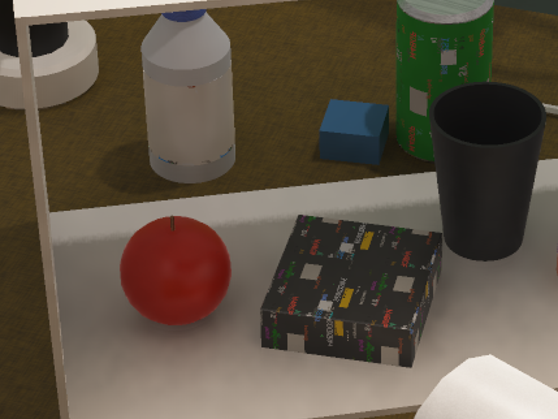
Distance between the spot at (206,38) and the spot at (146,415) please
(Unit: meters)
0.28 metres
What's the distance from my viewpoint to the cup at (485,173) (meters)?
1.37 metres
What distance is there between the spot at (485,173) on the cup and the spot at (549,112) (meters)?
0.21 metres
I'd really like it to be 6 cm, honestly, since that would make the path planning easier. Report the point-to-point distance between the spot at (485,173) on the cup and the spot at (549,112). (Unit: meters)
0.21 metres
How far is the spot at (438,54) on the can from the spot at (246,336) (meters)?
0.24 metres
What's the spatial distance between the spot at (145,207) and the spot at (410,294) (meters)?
0.22 metres
